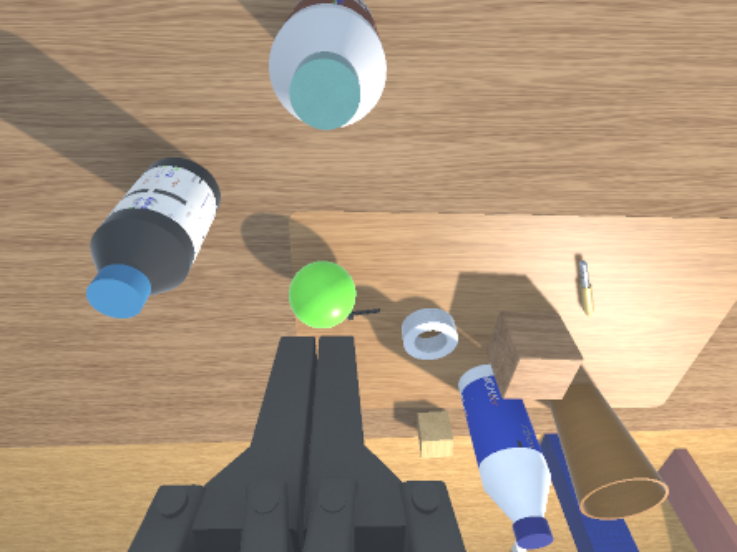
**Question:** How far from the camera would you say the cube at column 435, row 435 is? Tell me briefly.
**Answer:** It's about 524 millimetres away.

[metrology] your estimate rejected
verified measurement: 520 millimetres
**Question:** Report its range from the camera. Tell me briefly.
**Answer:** From what you told me, 520 millimetres.

